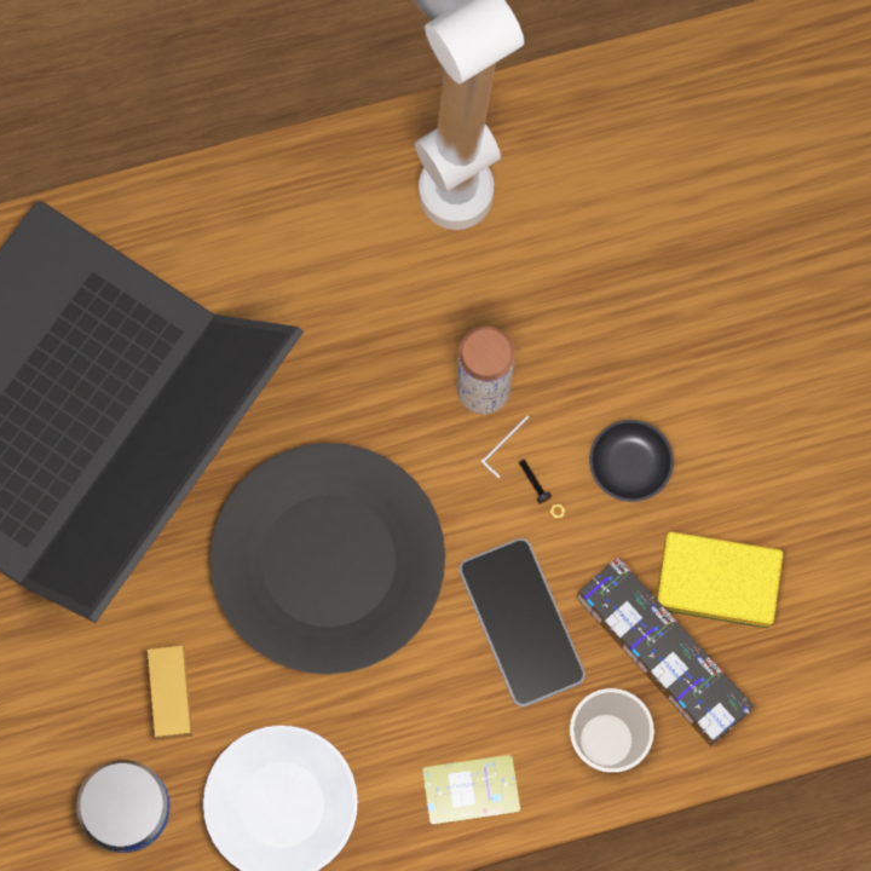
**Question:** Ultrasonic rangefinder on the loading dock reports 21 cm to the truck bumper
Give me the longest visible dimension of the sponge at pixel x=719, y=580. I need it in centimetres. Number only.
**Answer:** 11

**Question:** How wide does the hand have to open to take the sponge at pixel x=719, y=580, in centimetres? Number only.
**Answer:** 8

